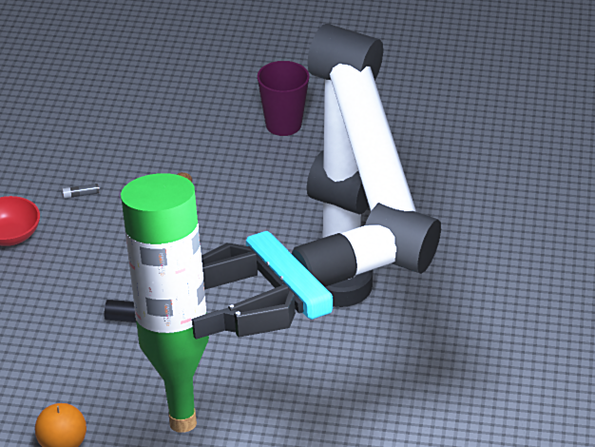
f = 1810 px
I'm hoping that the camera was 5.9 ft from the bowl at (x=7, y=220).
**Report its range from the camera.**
About 8.2 ft

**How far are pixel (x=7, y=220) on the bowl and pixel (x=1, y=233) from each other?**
About 0.1 ft

